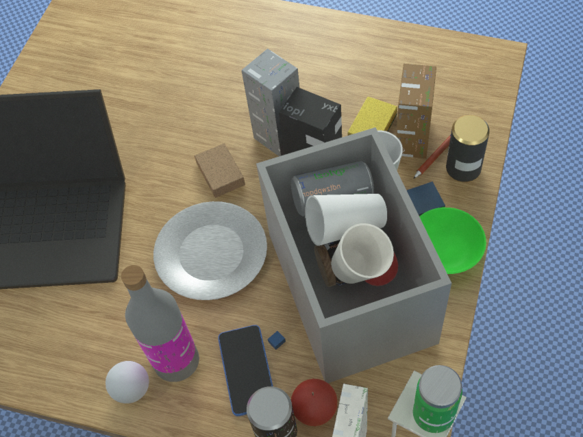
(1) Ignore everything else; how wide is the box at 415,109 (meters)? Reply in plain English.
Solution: The box at 415,109 has a width of 0.06 m.
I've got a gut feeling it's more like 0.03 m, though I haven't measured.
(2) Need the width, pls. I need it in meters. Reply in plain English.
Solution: The box at 415,109 measures 0.06 m across.
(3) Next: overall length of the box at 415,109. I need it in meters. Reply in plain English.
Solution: The overall length of the box at 415,109 works out to 0.17 m.
